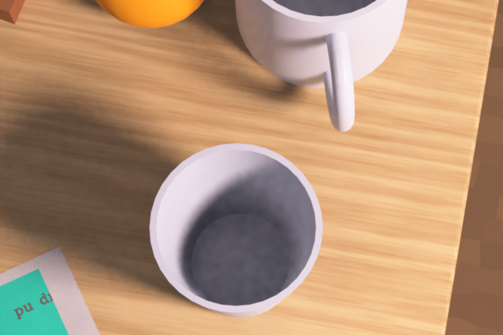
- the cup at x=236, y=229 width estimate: 0.08 m
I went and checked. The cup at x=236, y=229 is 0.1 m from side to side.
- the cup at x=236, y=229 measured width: 0.1 m
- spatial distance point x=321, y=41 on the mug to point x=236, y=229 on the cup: 0.14 m
